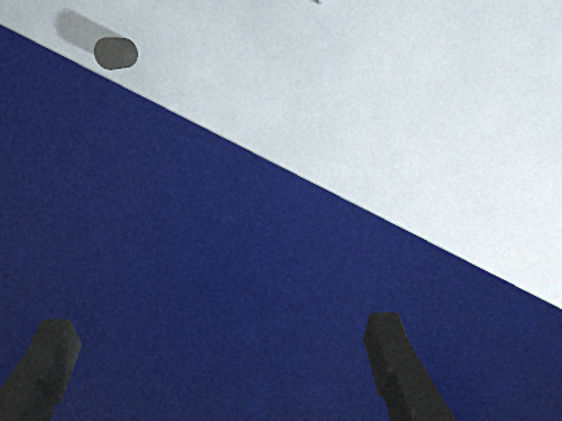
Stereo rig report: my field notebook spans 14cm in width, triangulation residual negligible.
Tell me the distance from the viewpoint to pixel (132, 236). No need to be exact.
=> Looks like 135cm.
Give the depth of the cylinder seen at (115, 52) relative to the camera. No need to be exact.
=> Approximately 28cm.
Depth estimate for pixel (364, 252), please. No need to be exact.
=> Around 133cm.
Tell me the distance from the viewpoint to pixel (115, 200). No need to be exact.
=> Estimated at 129cm.
